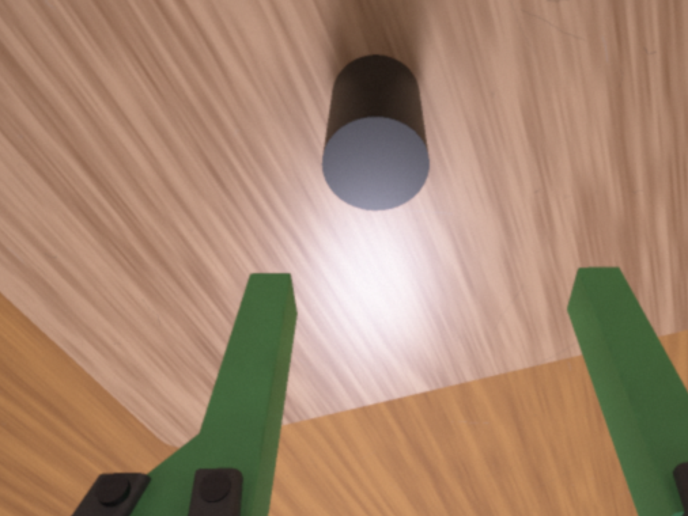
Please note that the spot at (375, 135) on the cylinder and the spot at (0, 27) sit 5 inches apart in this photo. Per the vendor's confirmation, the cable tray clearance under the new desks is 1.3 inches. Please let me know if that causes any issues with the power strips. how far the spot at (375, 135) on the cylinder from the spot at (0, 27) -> 5 inches.
